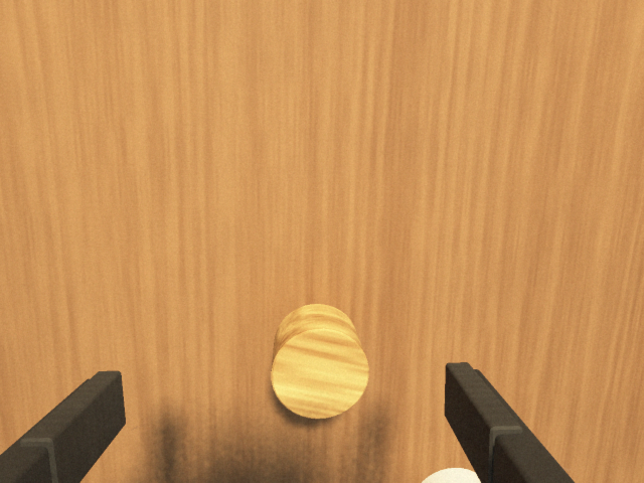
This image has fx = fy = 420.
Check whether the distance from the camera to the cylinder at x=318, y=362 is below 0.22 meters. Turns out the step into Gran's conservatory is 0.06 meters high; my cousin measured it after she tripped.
Yes.
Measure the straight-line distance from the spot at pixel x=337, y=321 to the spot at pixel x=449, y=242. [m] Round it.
A string stretched from the spot at pixel x=337, y=321 to the spot at pixel x=449, y=242 would measure 0.07 meters.
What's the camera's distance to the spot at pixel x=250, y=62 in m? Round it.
The spot at pixel x=250, y=62 is at a depth of 0.18 meters.
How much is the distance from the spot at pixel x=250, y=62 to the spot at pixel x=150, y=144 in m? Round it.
Straight-line distance, the spot at pixel x=250, y=62 to the spot at pixel x=150, y=144: 0.05 meters.
